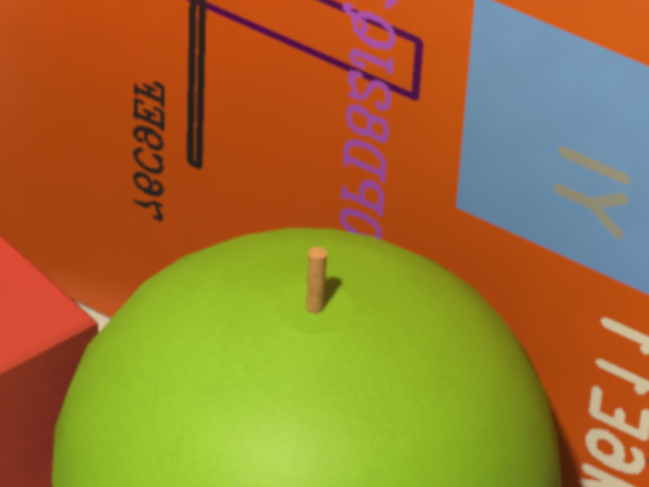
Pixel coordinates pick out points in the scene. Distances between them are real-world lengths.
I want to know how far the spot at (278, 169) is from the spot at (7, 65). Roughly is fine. 0.05m
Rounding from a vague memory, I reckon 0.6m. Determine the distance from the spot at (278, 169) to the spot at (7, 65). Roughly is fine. 0.05m
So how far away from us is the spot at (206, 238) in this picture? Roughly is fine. 0.54m
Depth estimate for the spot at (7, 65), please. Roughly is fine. 0.54m
